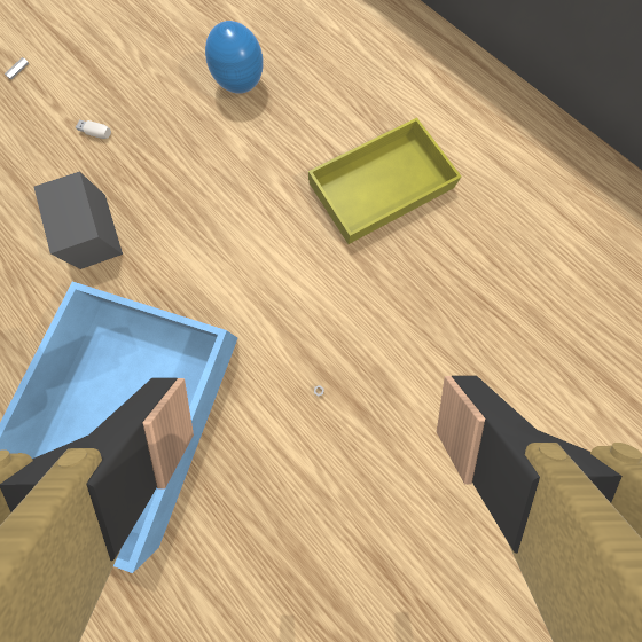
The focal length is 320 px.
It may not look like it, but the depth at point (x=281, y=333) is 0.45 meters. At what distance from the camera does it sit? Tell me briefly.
That's given as 0.45 meters.
